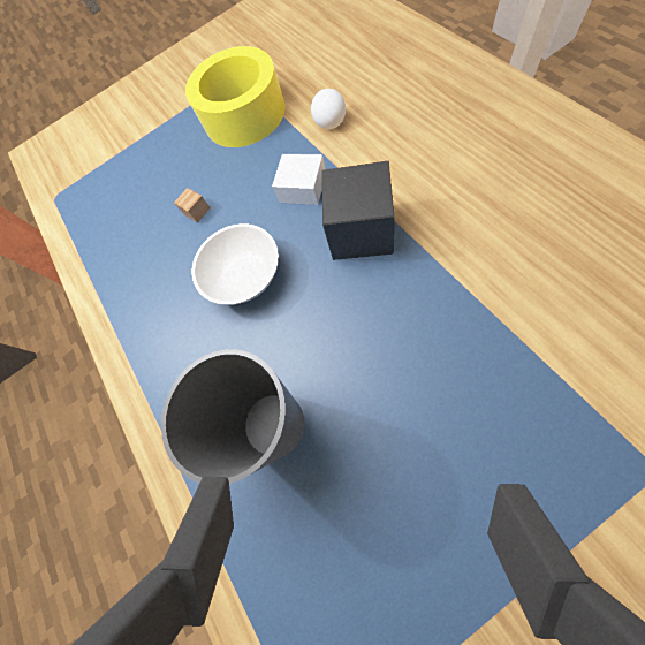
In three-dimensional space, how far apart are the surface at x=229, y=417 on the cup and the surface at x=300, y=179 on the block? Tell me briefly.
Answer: Around 24.5 centimeters, point to point.
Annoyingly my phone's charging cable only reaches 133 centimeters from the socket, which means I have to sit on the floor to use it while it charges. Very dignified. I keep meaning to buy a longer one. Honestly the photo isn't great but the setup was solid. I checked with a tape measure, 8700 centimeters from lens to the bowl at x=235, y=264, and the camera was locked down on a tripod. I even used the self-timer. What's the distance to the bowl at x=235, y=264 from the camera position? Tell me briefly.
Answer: Roughly 36 centimeters. The 8700 centimeters figure must have the wrong number or unit.
